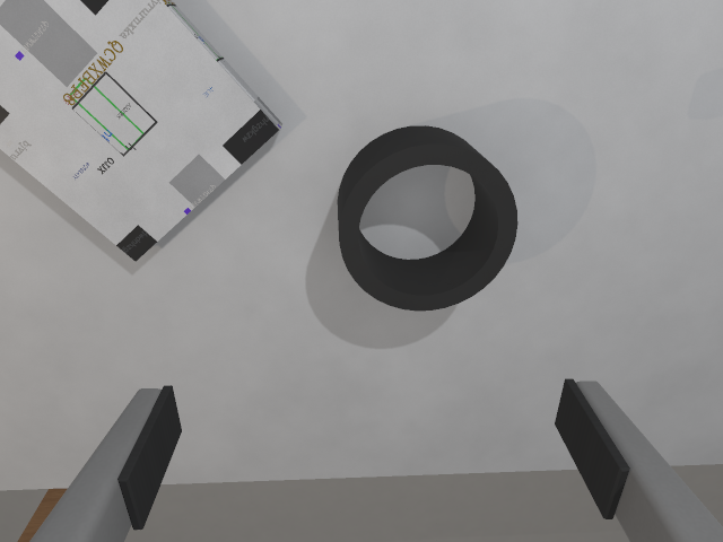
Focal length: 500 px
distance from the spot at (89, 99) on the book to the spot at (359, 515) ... 177.6cm
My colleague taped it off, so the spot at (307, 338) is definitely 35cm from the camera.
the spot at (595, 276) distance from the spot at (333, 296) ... 17.9cm
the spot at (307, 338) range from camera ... 35cm
